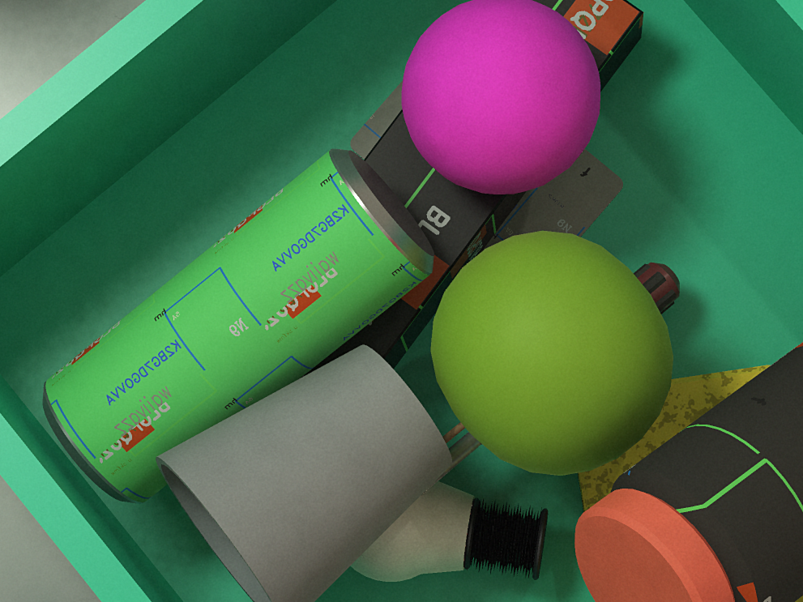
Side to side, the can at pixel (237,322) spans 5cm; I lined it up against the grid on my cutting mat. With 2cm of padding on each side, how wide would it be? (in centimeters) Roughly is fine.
9cm.

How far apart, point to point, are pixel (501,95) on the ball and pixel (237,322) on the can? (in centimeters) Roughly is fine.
11cm.

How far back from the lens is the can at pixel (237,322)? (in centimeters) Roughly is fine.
97cm.

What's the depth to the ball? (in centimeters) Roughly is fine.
96cm.

